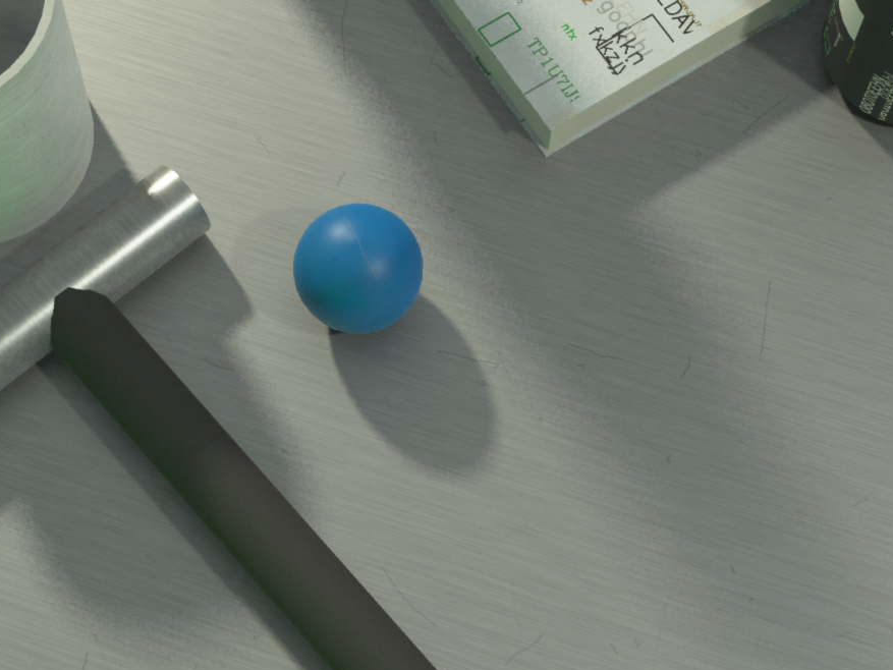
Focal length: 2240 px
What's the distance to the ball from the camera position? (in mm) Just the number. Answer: 715
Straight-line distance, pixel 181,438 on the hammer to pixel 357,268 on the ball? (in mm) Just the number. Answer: 78
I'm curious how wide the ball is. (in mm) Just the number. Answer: 42
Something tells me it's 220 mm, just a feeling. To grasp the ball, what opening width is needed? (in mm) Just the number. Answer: 42
